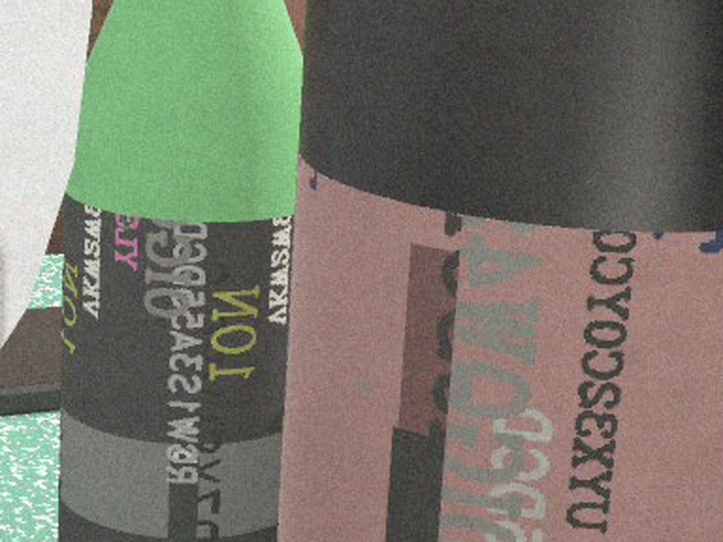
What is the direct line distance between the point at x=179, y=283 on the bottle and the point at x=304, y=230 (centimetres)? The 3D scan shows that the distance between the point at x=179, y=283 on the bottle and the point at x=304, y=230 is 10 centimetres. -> 10 centimetres.
